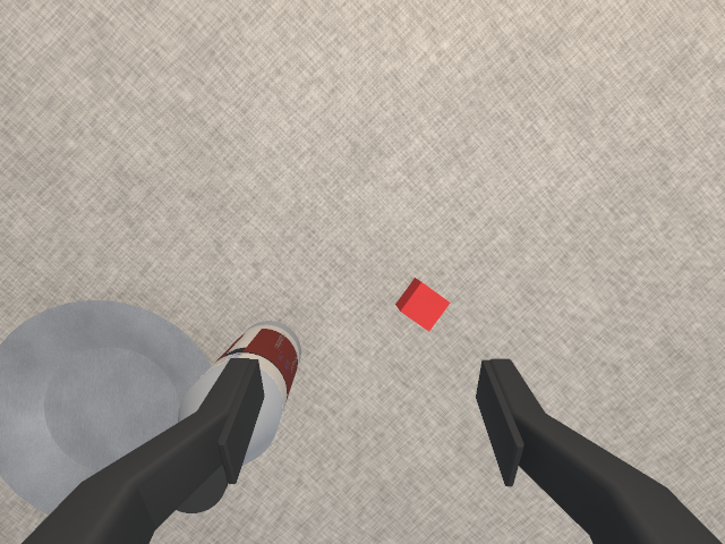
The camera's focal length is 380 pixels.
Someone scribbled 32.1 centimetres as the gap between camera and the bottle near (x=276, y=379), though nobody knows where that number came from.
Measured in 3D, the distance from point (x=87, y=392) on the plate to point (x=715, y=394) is 58.4 centimetres.
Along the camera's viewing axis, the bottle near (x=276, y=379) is 24 centimetres out.
